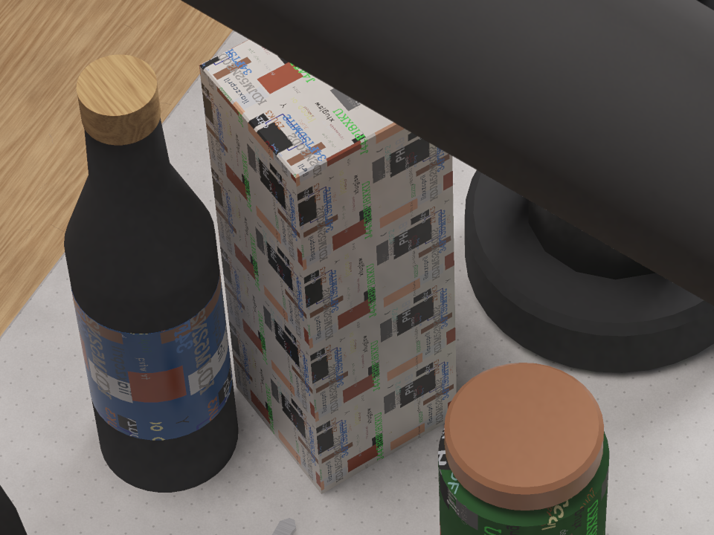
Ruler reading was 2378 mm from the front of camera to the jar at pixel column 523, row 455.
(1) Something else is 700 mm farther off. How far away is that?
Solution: 3078 mm.
